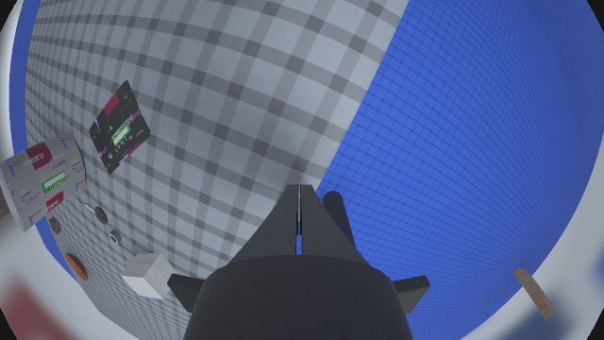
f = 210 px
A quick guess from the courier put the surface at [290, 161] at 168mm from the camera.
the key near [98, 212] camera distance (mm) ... 163
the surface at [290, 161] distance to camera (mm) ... 136
